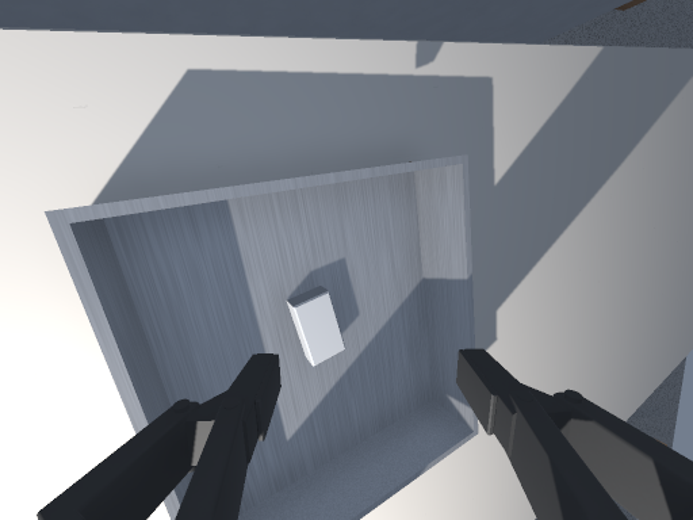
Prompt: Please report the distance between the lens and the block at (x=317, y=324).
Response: Roughly 0.259 metres.

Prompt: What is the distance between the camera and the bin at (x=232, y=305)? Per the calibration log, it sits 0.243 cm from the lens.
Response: It looks closer to 0.243 metres, so I'd double-check that 0.243 cm.

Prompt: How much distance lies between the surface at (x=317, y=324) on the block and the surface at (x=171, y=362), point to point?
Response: ~0.118 metres

